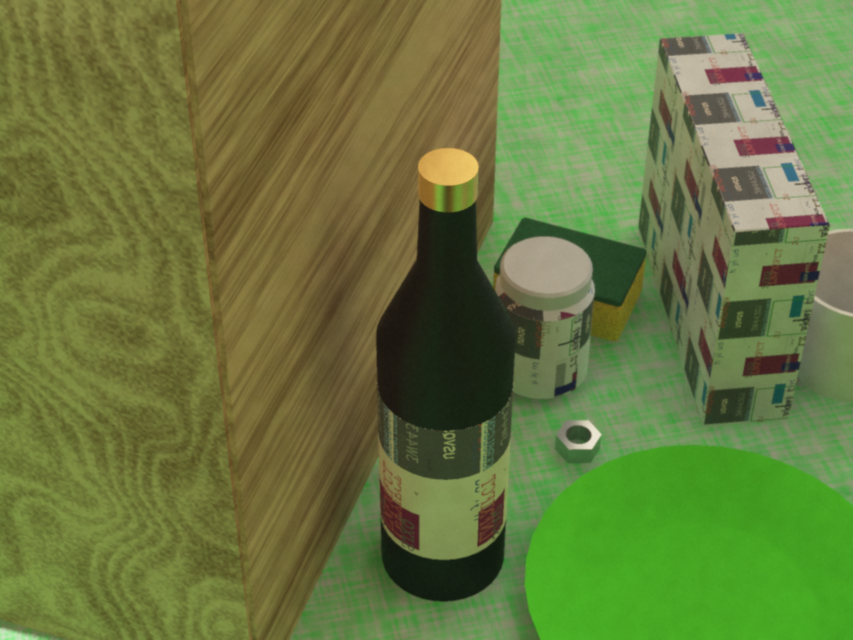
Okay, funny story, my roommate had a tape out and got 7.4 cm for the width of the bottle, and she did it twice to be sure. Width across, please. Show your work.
Real size = 7.4 cm (your figure)
There's nothing to calculate: the width is 7.4 cm.
